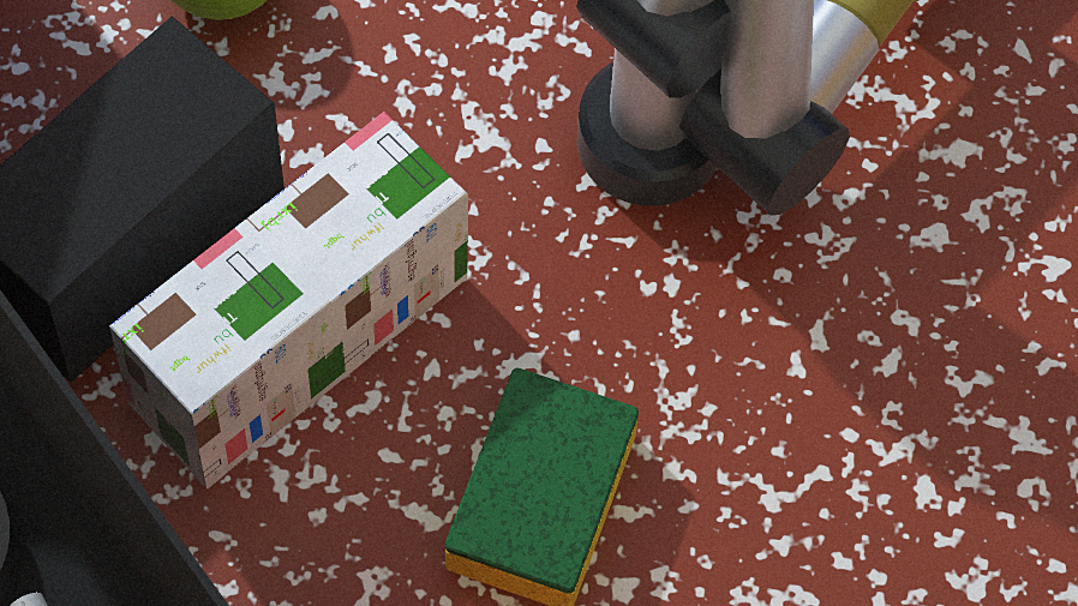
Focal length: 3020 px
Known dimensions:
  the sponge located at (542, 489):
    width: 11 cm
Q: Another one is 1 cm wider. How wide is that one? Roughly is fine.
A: 12 cm
